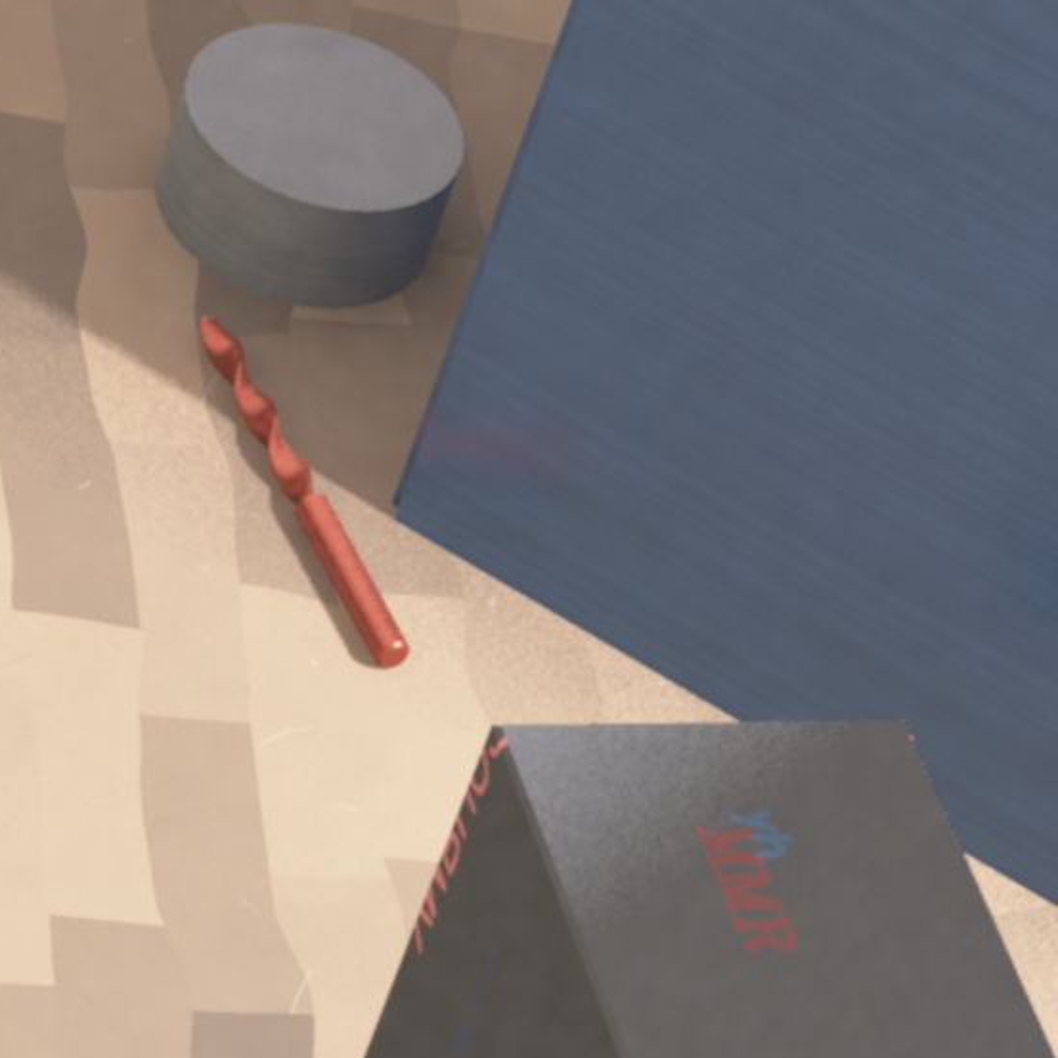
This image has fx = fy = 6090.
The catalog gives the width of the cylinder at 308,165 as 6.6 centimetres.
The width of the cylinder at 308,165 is 6.6 centimetres.
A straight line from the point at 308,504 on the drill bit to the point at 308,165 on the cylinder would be 9.4 centimetres long.
